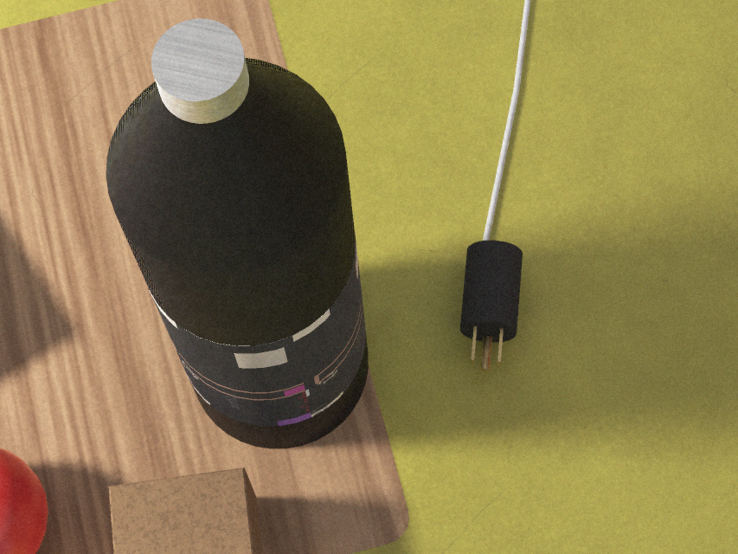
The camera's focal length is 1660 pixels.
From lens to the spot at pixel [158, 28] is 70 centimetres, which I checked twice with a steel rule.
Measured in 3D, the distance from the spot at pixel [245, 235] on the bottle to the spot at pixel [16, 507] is 18 centimetres.
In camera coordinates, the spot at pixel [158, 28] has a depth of 70 centimetres.
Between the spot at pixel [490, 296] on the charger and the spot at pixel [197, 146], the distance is 22 centimetres.
